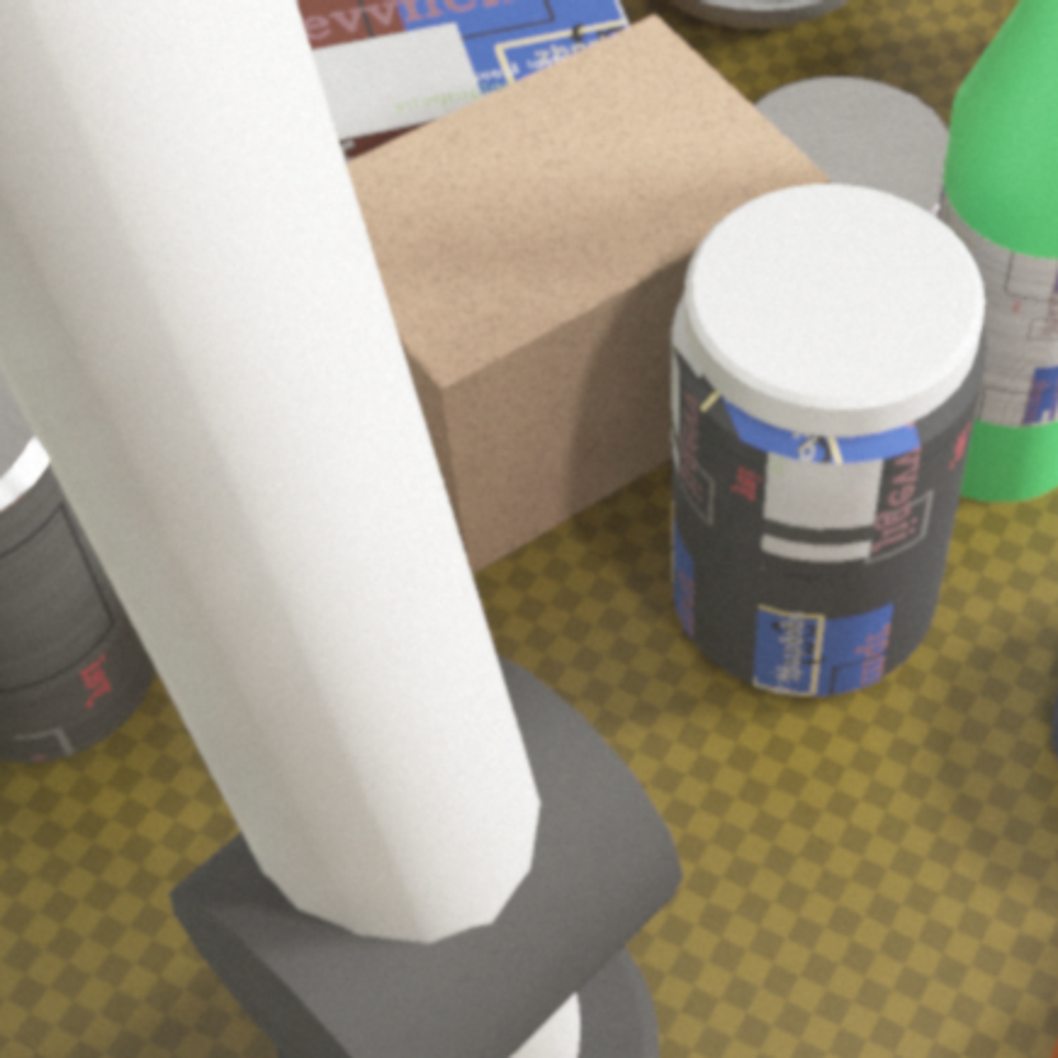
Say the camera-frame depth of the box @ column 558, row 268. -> I'd estimate 57.1 cm.
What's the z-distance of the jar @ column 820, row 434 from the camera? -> 49.5 cm or so.
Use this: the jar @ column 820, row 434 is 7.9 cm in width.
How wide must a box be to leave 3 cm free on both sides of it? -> Going by the figure you gave, it's 13.9 cm.
